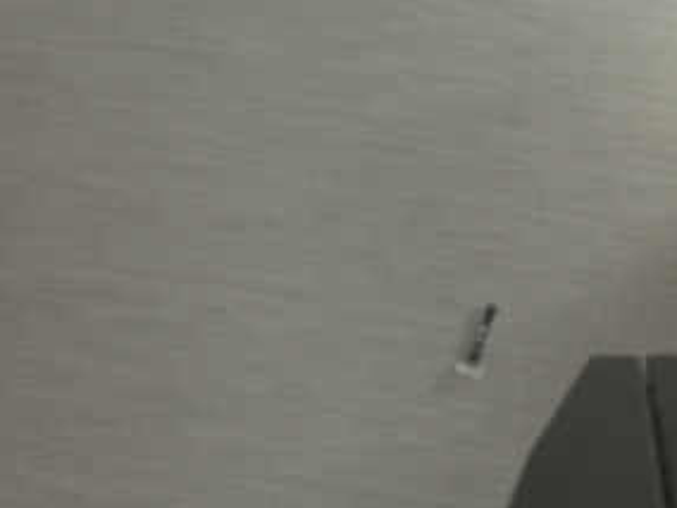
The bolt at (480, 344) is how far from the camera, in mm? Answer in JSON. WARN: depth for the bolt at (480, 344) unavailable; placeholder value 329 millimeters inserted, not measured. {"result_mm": 425}
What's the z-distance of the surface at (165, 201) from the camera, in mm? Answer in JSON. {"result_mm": 446}
